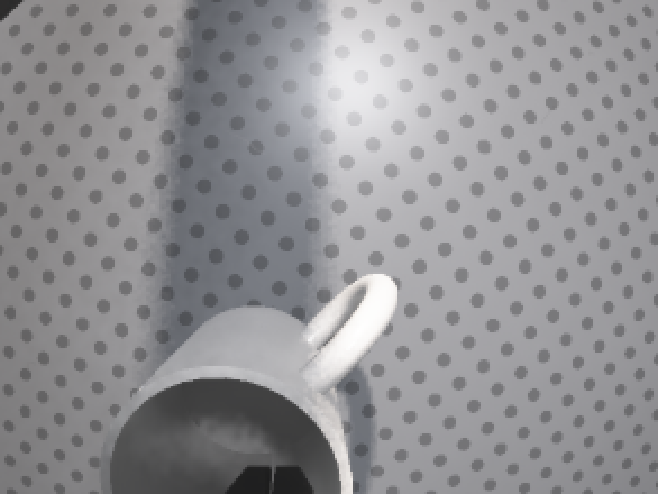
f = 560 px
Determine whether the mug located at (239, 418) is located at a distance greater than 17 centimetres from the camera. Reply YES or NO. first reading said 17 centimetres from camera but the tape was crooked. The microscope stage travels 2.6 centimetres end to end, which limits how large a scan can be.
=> YES
